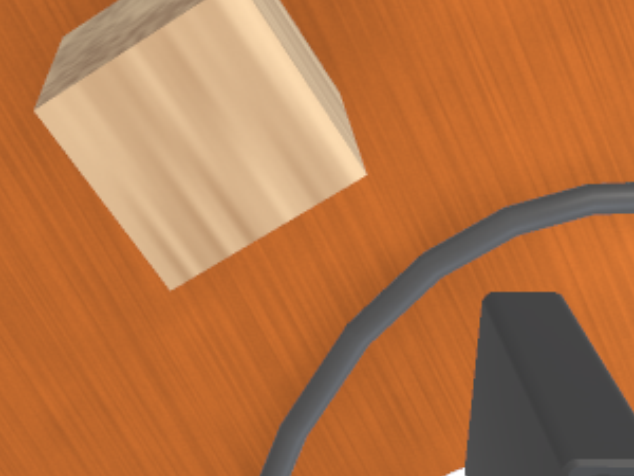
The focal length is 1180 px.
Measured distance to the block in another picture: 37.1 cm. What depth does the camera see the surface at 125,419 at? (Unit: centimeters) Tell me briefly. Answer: Along the camera's viewing axis, the surface at 125,419 is 28.1 cm out.
